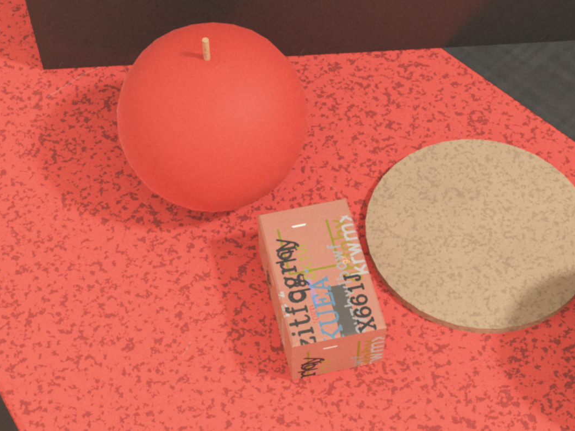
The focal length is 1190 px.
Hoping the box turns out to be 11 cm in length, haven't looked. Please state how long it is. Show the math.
Distance: about 46.0 cm
Edges: (301, 206), (343, 369)
Size in pixels = sqrt((343 - 301)^2 + (369 - 206)^2) = 168 px
True size = distance * size in pixels / focal length = 46.0 * 168 / 1190 = 6.5 cm
